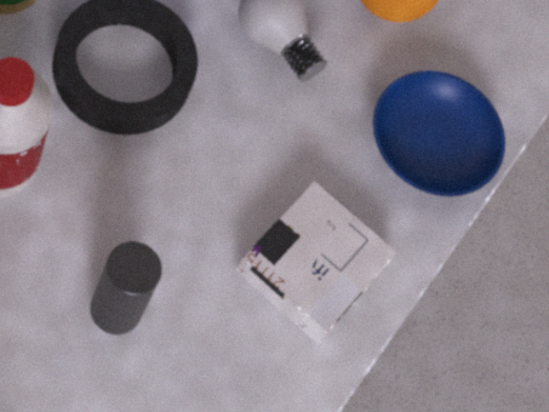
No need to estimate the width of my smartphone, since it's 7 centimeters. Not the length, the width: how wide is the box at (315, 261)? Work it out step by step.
Depth: about 117.4 cm
Edges: (273, 224), (357, 297)
Span in pixels = sqrt((357 - 273)^2 + (297 - 224)^2) = 111 px
Focal length: about 1670 px
True span = depth * span in pixels / focal length = 117.4 * 111 / 1670 = 7.8 cm
